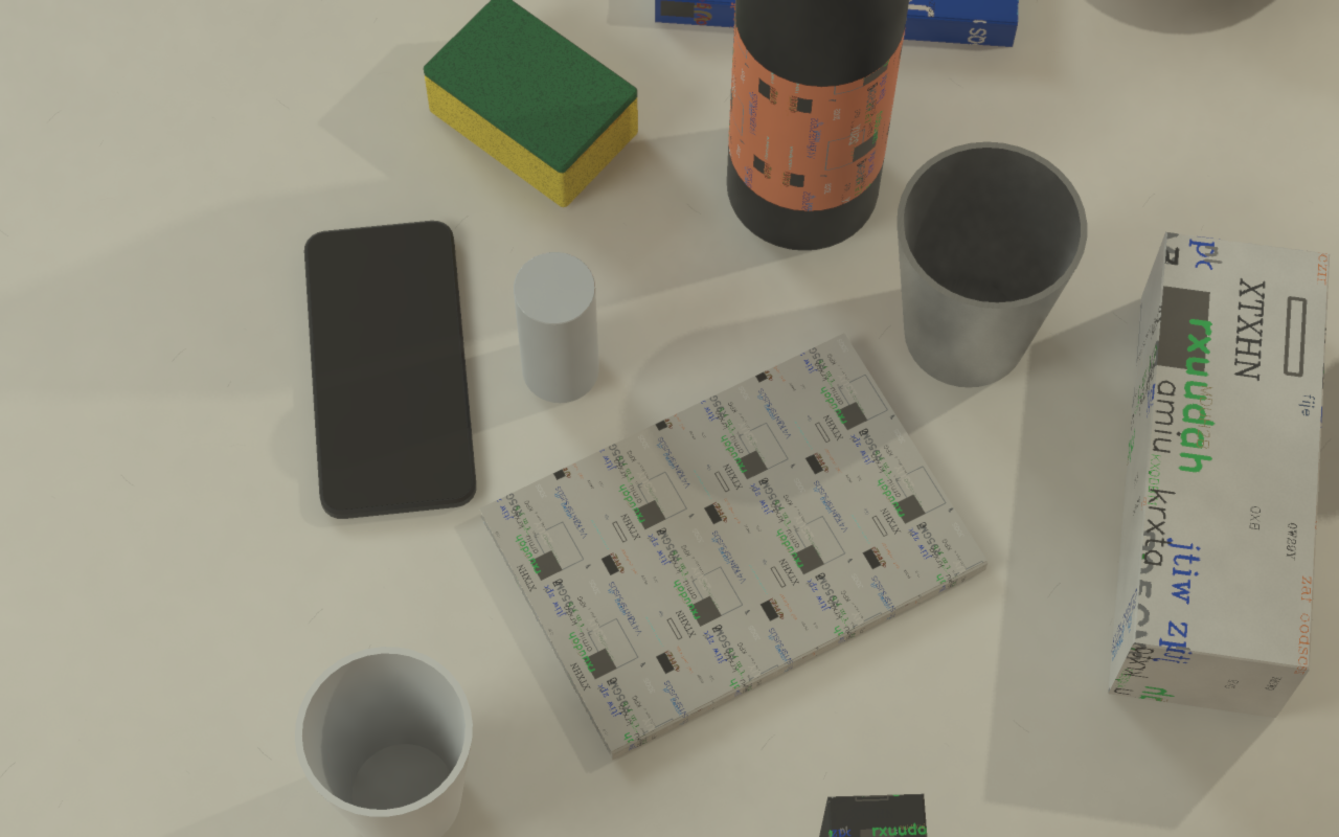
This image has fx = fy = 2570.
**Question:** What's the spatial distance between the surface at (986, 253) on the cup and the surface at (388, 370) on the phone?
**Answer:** Around 292 mm.

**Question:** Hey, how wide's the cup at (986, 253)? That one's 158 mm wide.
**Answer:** 158 mm.

